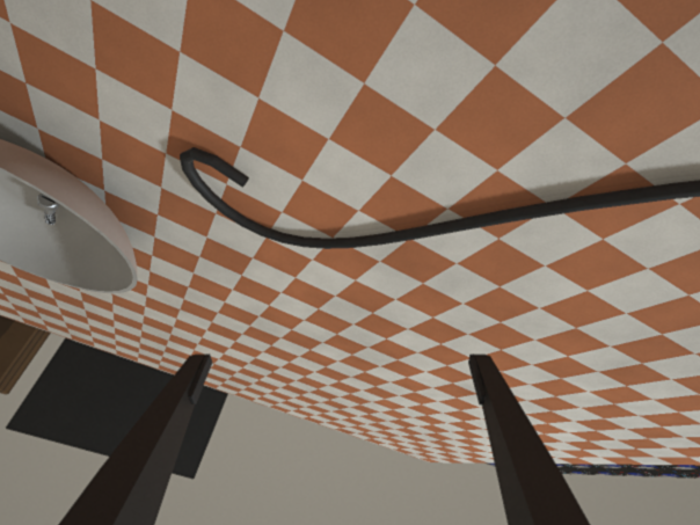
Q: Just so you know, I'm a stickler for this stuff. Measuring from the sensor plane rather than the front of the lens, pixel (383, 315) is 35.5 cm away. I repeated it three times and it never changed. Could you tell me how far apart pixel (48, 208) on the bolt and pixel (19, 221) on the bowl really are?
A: 6.8 cm.
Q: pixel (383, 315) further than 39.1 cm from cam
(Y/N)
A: N.
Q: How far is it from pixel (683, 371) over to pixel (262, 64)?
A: 37.1 cm.
